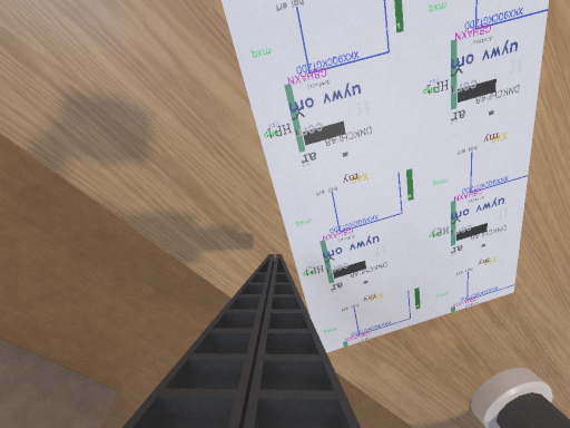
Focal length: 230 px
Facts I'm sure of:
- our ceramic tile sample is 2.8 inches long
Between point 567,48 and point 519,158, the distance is 3.1 inches.
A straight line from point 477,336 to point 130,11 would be 15.9 inches long.
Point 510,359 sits 10.6 inches from the camera.
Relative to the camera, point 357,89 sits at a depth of 6 inches.
